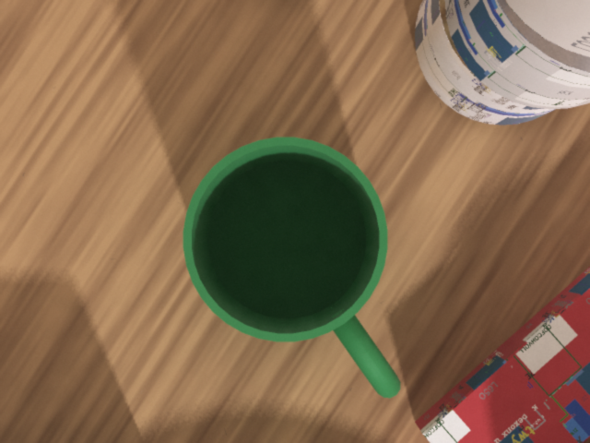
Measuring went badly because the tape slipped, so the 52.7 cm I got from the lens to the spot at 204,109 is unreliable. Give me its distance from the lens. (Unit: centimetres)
61 cm.
